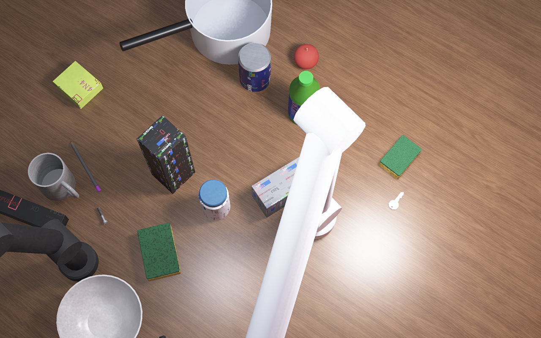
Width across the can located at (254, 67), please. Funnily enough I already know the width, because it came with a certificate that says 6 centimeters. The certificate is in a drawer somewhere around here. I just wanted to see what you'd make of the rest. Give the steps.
Actual span ≈ 6.0 cm (your figure)
Answer: 6.0 cm
